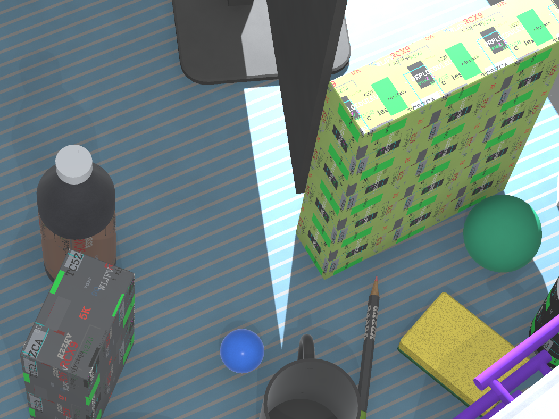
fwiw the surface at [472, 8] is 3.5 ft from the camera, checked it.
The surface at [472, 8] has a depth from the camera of 3.5 ft.
